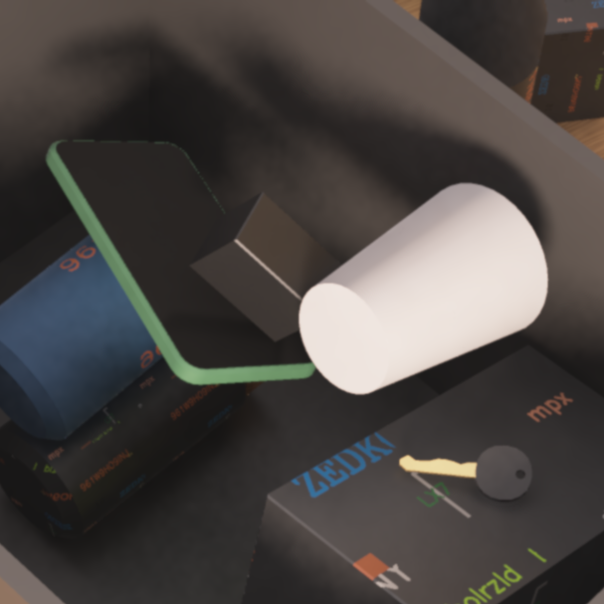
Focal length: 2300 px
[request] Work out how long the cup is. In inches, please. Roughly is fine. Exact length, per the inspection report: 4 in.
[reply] 4
